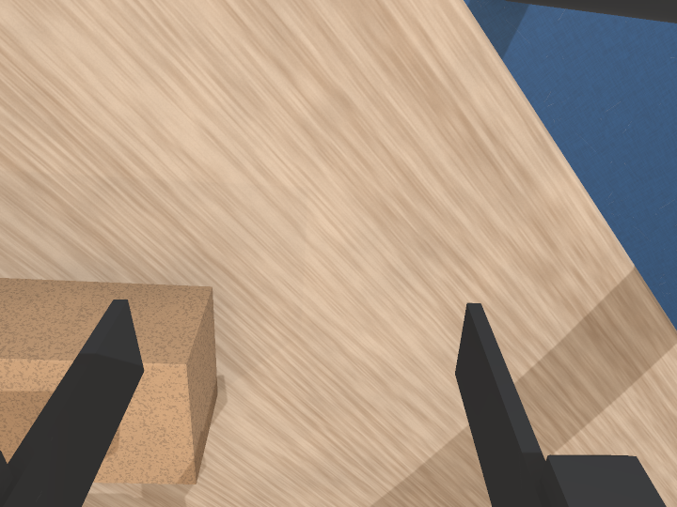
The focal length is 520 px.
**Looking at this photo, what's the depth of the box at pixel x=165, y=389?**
About 0.26 m from the camera.

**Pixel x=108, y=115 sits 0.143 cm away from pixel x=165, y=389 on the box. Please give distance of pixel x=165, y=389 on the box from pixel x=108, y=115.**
That 0.143 cm doesn't fit this picture. I'd estimate 0.143 m.

